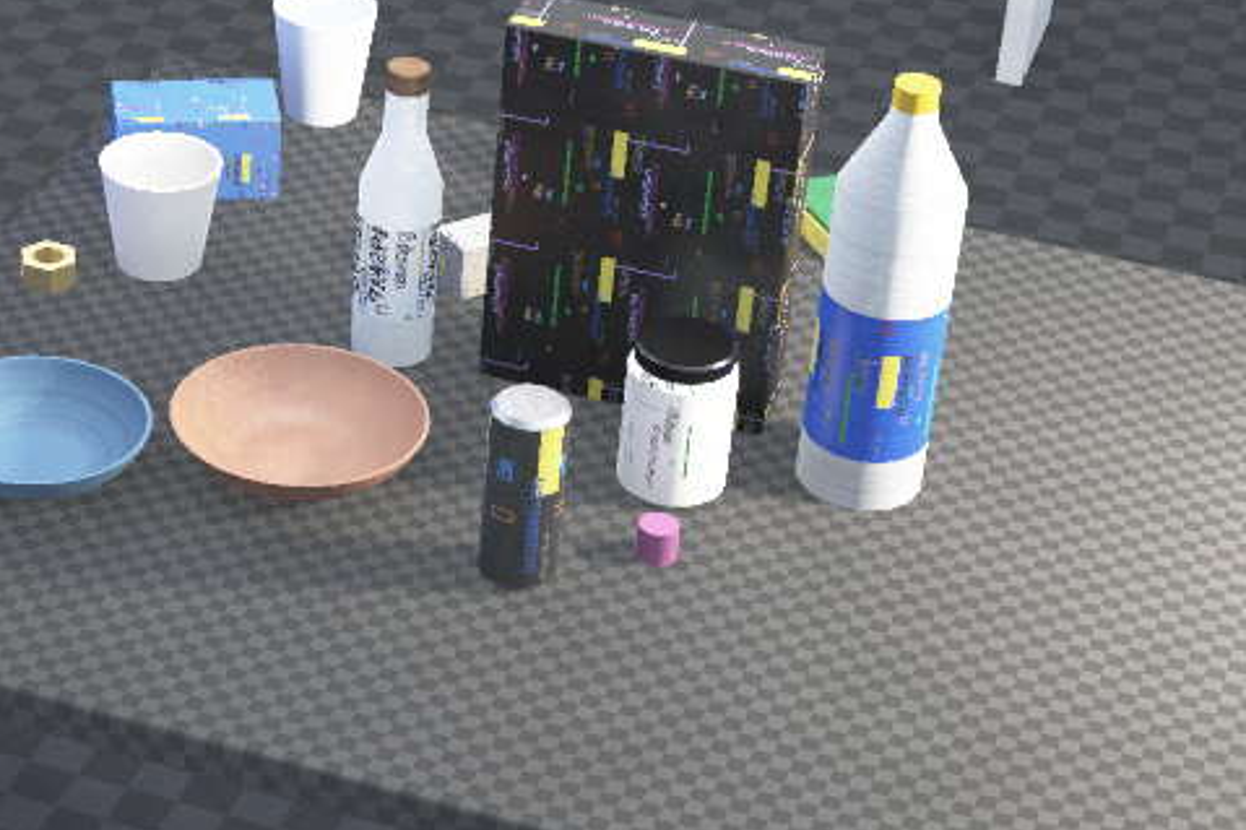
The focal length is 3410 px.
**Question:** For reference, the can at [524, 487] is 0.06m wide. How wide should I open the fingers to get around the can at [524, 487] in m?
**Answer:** For the can at [524, 487], the width is 0.06m.

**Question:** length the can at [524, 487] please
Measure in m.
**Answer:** The longest visible dimension of the can at [524, 487] is 0.16m.

